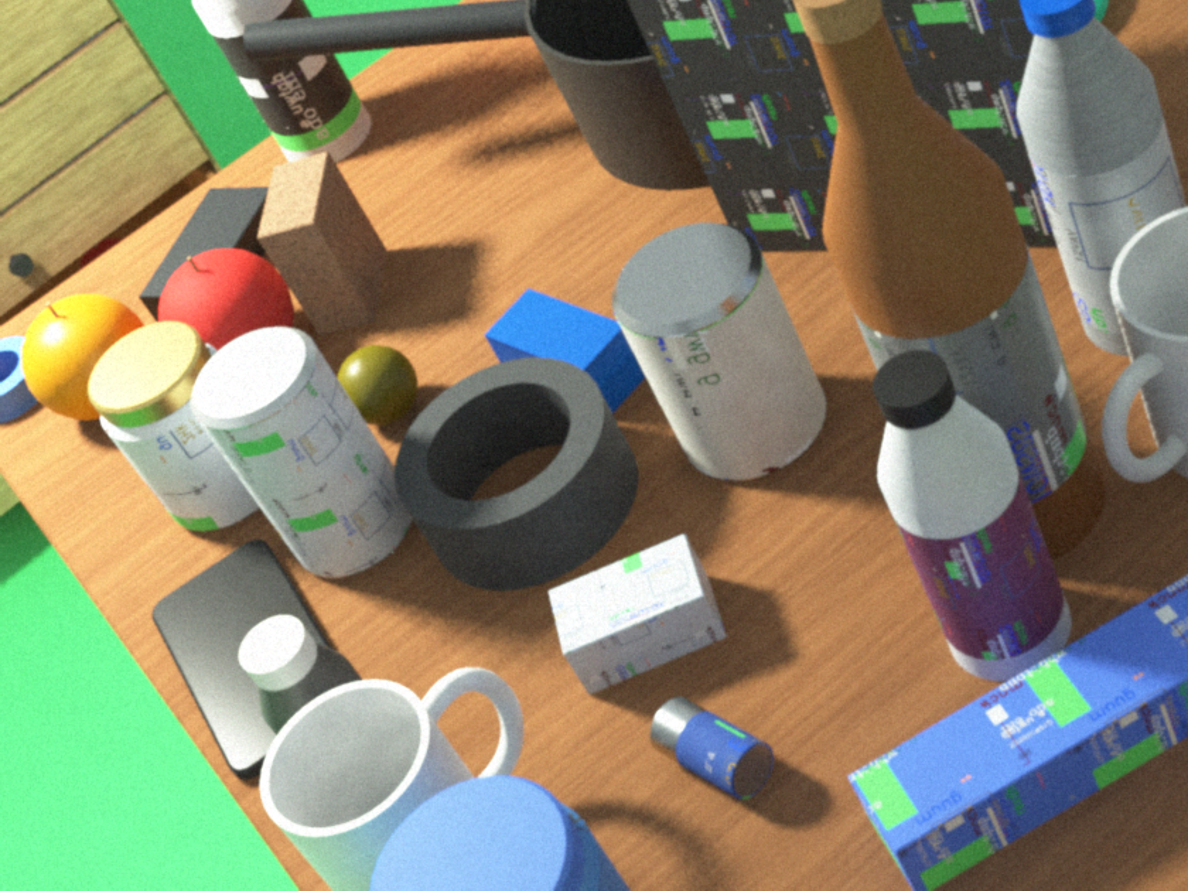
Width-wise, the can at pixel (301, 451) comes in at 0.06 m.
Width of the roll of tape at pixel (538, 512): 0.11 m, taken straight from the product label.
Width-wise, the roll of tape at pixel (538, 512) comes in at 0.11 m.
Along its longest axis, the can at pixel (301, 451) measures 0.13 m.
